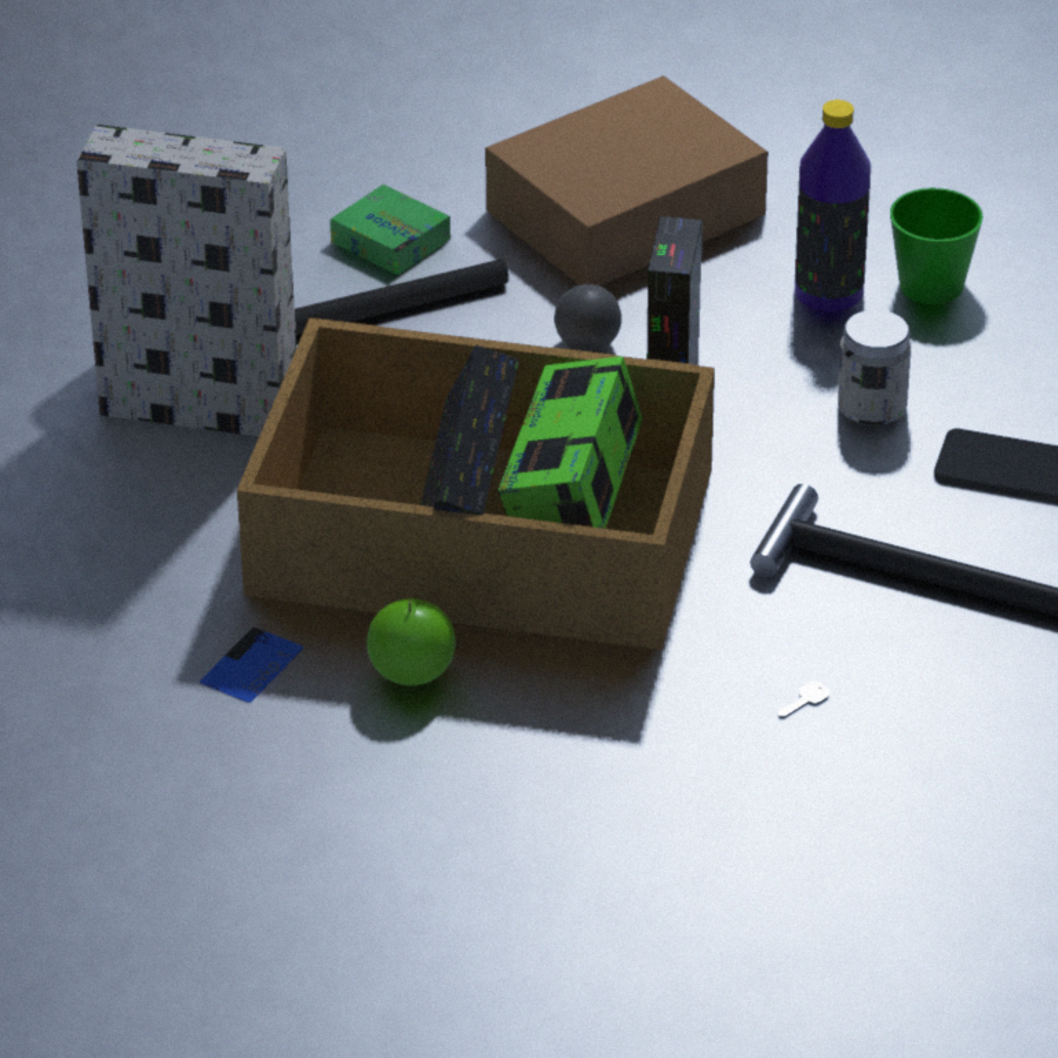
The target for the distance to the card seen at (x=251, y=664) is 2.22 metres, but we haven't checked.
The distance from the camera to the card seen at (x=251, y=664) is 3.55 metres.
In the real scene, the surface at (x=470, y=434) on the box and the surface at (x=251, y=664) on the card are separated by 0.28 metres, point to point.
